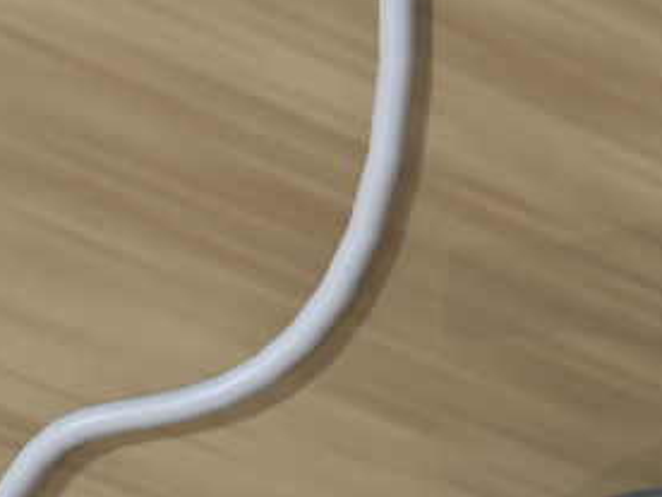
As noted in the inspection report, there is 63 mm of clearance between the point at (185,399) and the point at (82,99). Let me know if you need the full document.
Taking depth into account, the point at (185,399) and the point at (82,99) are 63 mm apart.
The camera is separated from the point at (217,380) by 240 mm.
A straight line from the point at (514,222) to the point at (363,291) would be 33 mm long.
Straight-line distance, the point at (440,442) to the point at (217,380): 50 mm.
